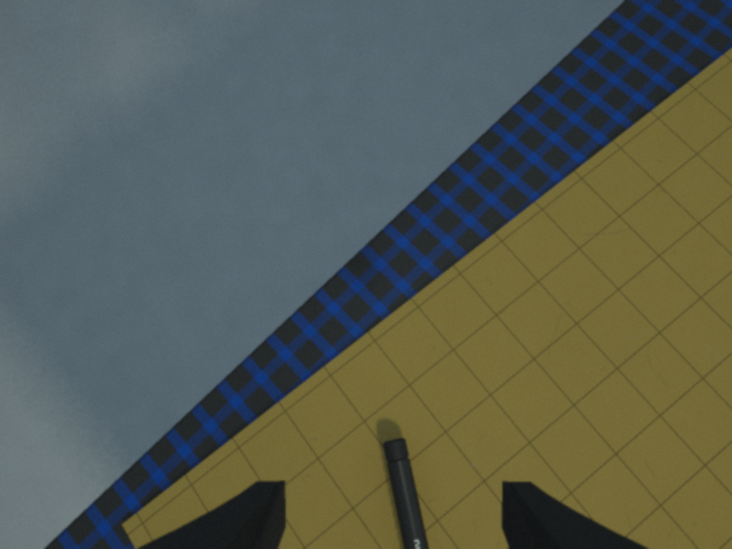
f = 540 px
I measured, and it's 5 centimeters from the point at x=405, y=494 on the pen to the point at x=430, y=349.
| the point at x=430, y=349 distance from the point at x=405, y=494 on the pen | 5 centimeters |
